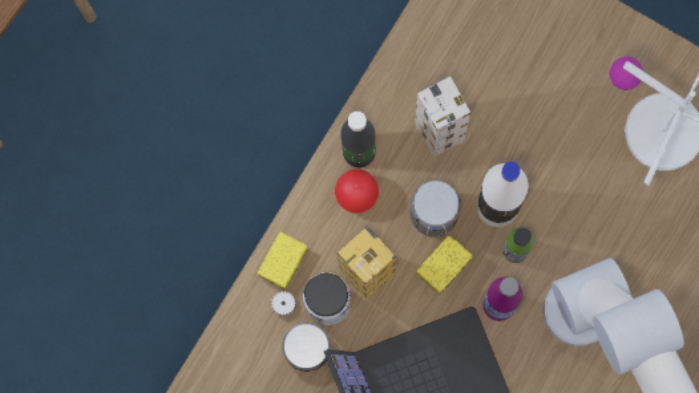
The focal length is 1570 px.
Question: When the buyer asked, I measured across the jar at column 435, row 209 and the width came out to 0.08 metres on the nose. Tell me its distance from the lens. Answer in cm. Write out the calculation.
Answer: Actual size = 8.0 cm (your figure)
Opposite edges: (411, 209), (459, 209)
Apparent size = 459 − 411 = 48 px
Distance = focal length × actual size ÷ apparent size = 1570 × 8.0 ÷ 48 = 261.7 cm
